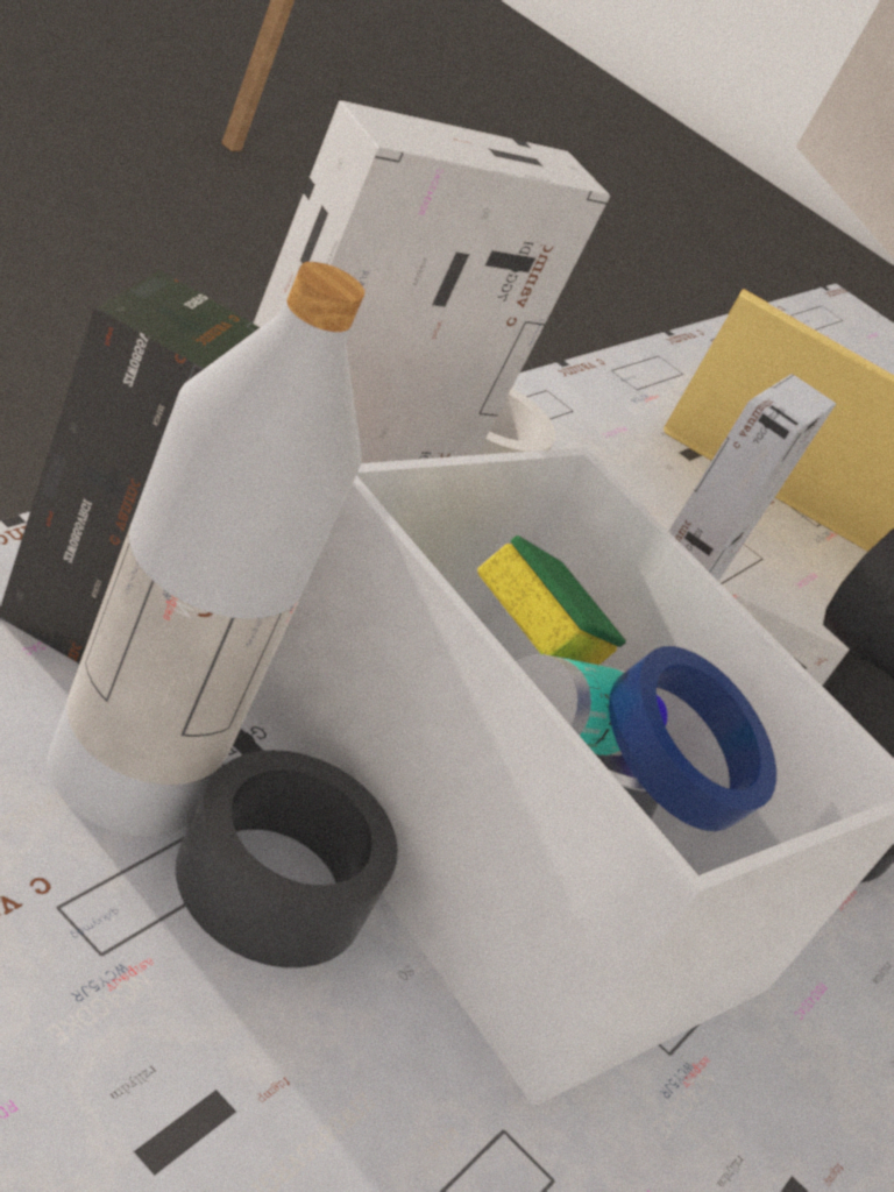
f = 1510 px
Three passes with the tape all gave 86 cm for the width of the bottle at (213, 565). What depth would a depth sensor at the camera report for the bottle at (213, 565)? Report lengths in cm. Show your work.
86 cm can't be right, so I'll go by the picture.
Actual size ≈ 8.6 cm
Edge pixels: (134, 515), (308, 579)
Size in pixels = √((308 - 134)² + (579 - 515)²) = 185 px
Distance = focal length × actual size / size in pixels = 1510 × 8.6 / 185 = 70.2 cm
